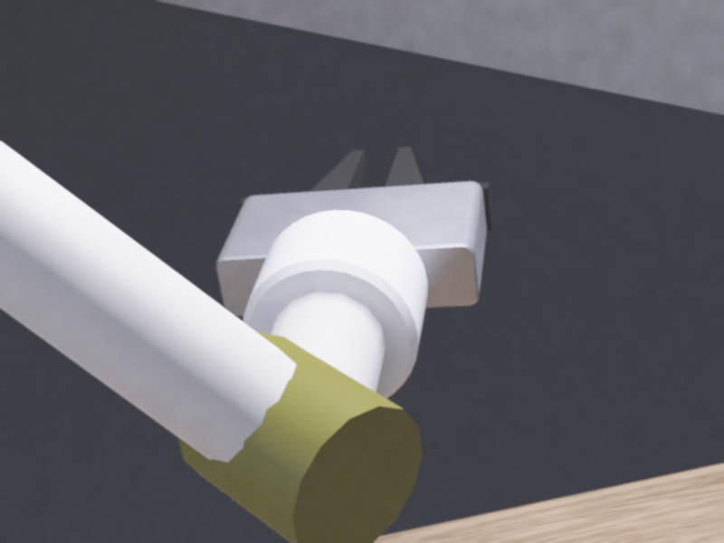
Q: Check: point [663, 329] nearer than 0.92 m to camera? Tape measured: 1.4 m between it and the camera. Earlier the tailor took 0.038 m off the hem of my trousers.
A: nope
